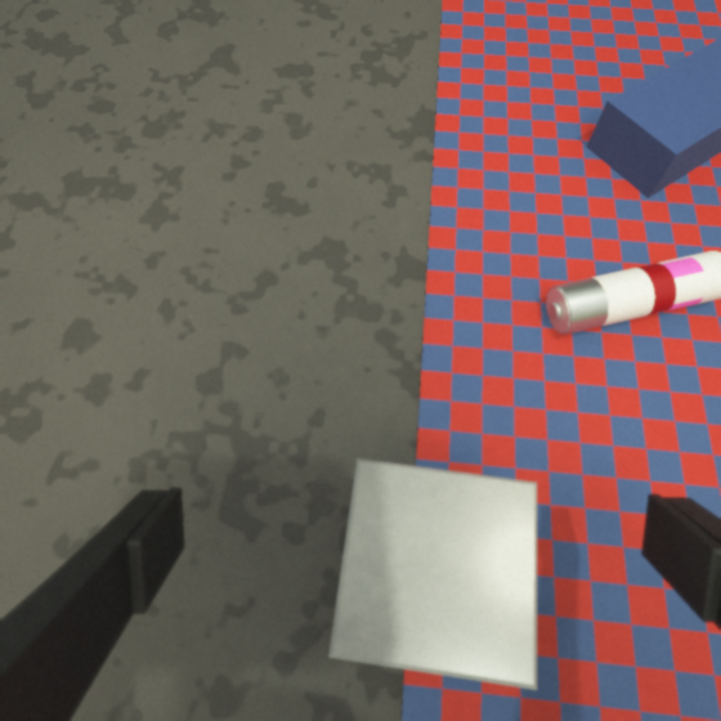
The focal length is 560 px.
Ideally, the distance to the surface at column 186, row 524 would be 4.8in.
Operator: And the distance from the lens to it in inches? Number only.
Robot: 5.6
